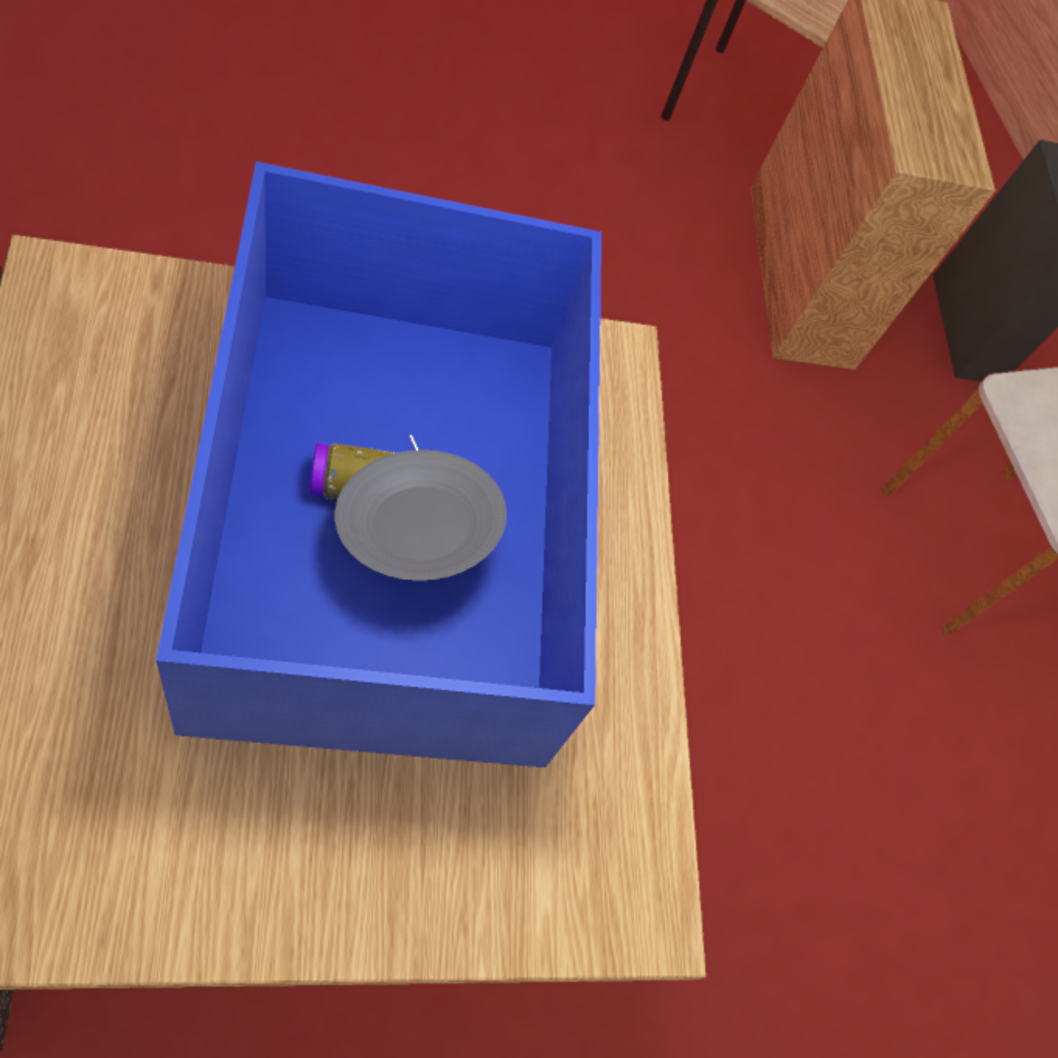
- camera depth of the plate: 1.26 m
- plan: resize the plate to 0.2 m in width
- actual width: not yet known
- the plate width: 0.19 m
